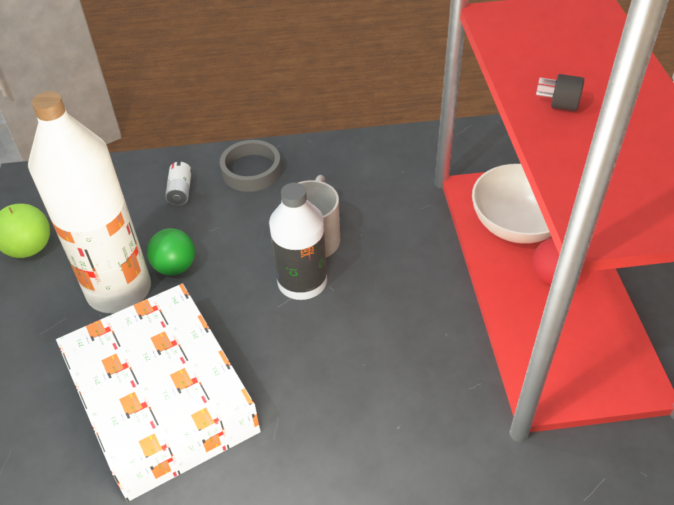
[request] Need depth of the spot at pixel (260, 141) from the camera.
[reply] Approximately 1192 millimeters.
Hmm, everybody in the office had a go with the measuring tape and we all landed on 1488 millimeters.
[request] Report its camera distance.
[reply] 1488 millimeters, as you mentioned.
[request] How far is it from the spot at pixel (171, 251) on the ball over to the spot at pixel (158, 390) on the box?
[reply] 270 millimeters
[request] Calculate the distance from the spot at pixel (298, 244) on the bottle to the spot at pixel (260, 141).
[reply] Straight line: 395 millimeters.
